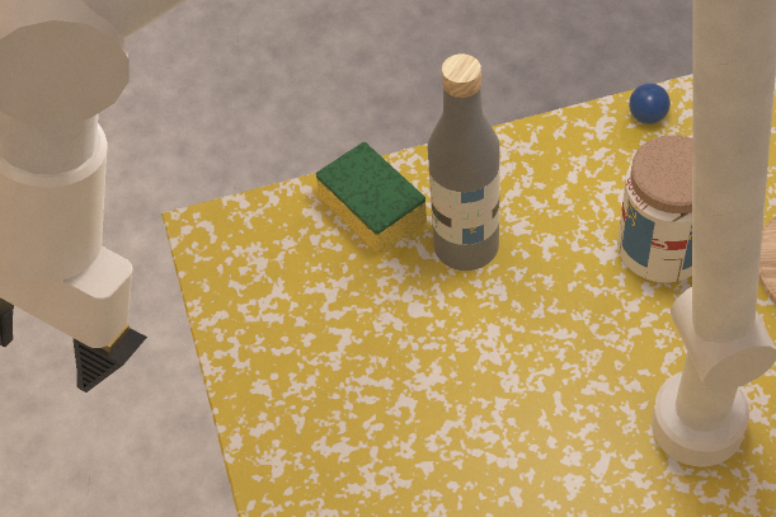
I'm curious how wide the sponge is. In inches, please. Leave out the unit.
2.6

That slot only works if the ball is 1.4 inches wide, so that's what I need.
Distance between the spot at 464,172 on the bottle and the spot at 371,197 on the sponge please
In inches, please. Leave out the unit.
5.7

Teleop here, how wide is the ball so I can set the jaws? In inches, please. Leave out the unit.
1.5

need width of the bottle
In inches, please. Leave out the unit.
2.3

